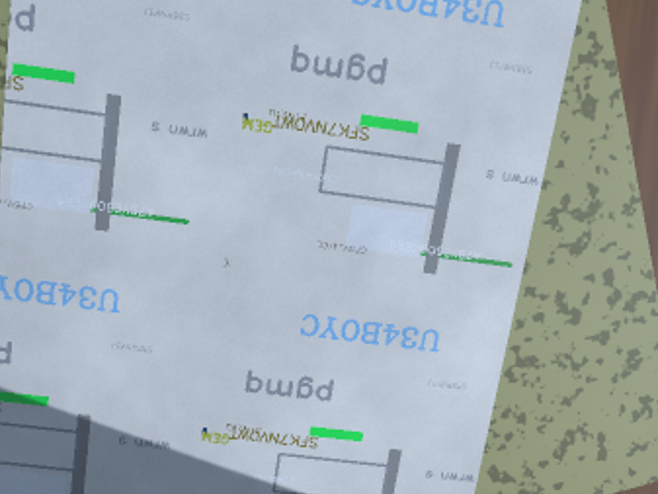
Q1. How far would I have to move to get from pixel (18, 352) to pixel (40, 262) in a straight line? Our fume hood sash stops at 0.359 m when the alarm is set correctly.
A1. Roughly 0.039 m

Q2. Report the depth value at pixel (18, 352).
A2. Roughly 0.356 m

